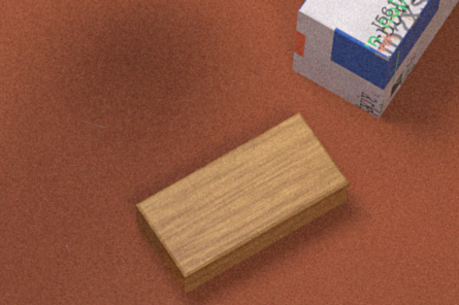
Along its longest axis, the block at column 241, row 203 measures 0.12 m.
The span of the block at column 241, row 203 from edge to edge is 0.06 m.
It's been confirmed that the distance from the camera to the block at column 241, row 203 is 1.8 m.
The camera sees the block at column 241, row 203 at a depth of 1.8 m.
